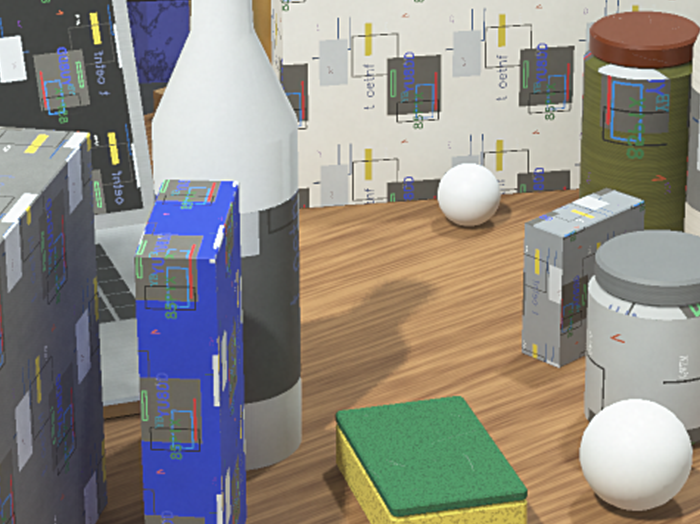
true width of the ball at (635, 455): 0.06m
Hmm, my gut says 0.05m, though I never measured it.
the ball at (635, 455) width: 0.06m
